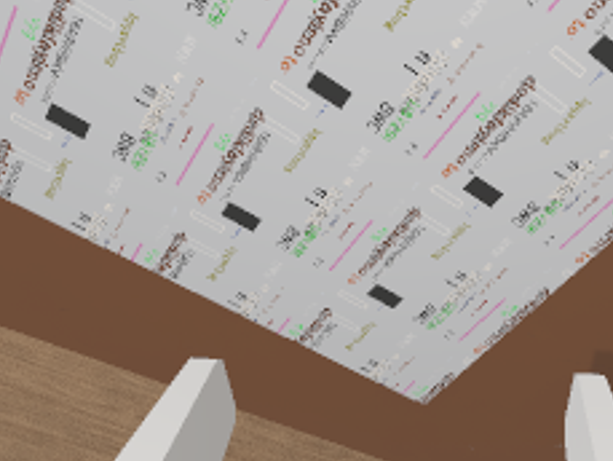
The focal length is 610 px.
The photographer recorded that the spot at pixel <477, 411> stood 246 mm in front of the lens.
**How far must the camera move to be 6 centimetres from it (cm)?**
18.6 centimetres

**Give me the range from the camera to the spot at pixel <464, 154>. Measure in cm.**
about 17.8 centimetres

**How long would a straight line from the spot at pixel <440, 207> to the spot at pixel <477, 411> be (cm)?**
about 10.3 centimetres

